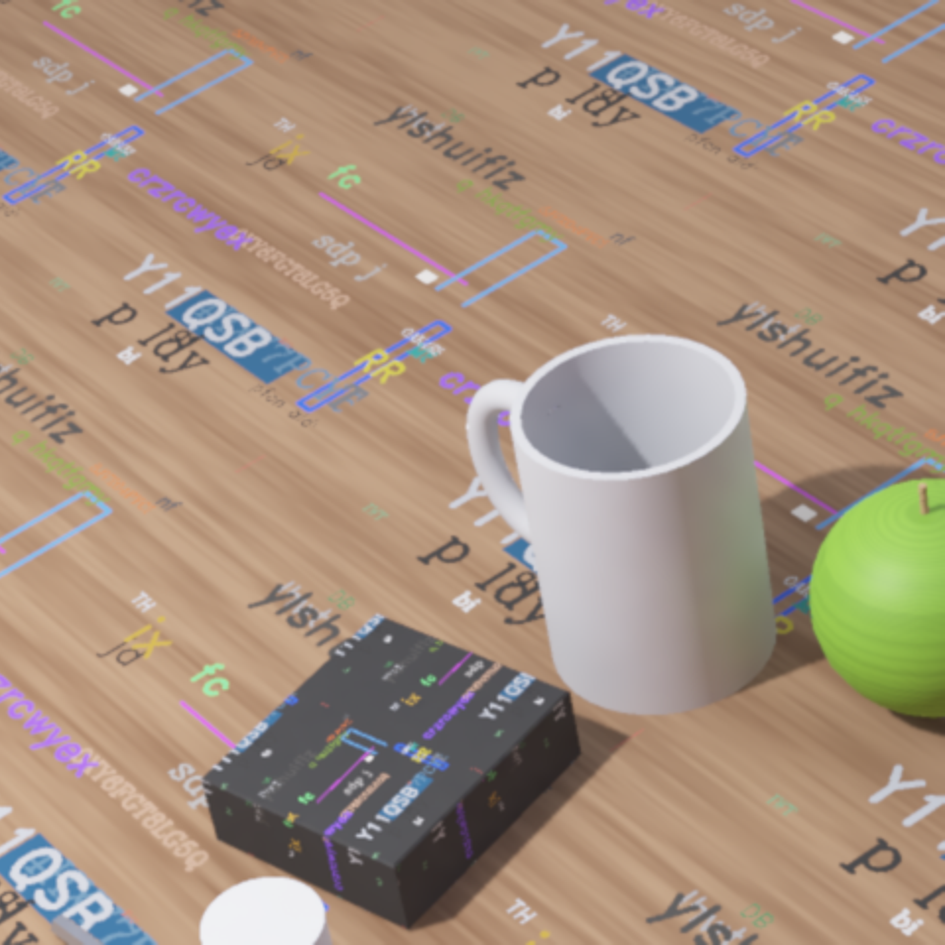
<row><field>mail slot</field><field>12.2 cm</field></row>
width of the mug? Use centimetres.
7.3
